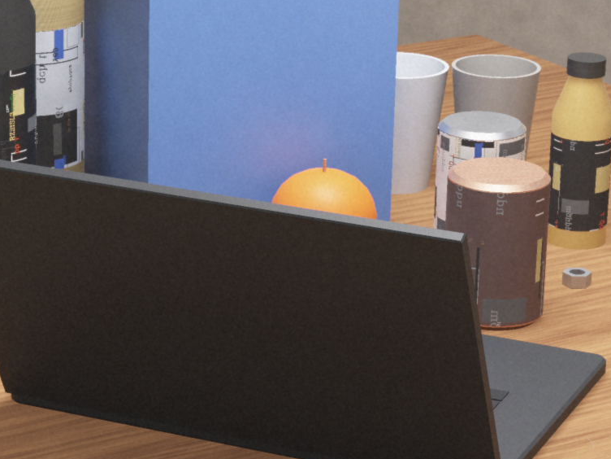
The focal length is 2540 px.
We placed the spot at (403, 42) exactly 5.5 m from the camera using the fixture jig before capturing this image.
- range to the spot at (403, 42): 5.5 m.
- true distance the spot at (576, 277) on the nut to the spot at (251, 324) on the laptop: 0.4 m.
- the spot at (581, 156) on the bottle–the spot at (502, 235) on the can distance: 0.2 m.
